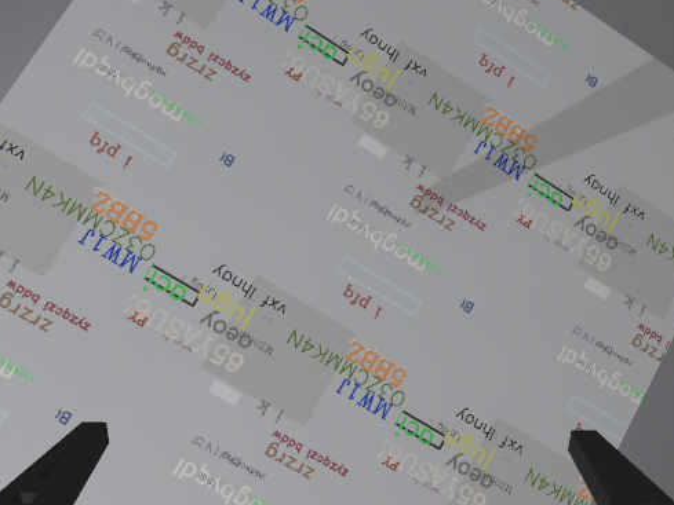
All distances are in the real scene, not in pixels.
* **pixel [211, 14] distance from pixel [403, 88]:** 0.06 m
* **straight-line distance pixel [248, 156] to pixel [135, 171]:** 0.03 m
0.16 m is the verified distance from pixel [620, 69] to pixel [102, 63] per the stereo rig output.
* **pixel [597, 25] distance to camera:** 0.19 m
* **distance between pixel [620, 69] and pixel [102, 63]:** 0.16 m
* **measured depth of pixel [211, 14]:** 0.17 m
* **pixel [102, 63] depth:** 0.17 m
